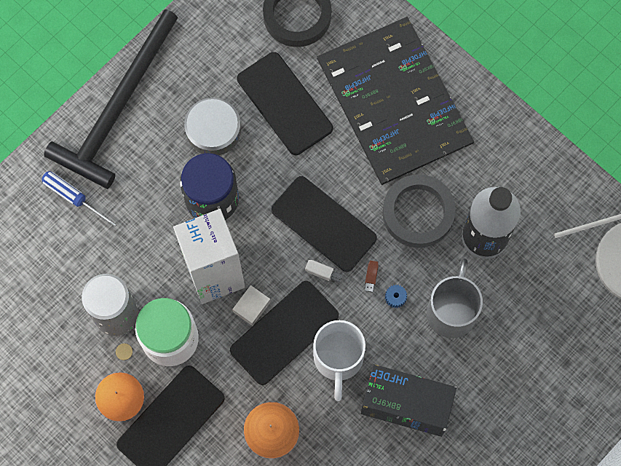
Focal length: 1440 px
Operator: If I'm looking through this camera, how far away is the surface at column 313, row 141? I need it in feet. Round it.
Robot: 7 ft.
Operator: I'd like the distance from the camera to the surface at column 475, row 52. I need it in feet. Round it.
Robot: 10 ft.
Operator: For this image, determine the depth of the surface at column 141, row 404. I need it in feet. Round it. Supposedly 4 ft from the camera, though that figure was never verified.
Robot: 7 ft.
